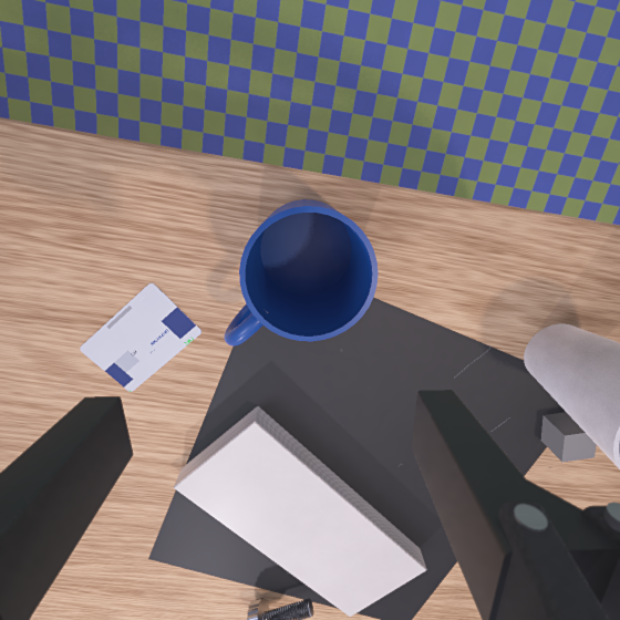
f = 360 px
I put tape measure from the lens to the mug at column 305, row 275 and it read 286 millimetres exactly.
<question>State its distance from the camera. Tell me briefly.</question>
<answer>Using the given value, 286 millimetres.</answer>
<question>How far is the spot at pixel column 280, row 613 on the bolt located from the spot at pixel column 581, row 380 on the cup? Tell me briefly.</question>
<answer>388 millimetres</answer>
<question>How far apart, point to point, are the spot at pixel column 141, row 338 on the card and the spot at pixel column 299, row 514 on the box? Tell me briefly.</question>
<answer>221 millimetres</answer>
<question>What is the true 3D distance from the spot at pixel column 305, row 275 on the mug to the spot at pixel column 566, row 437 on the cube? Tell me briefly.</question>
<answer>Straight line: 272 millimetres.</answer>
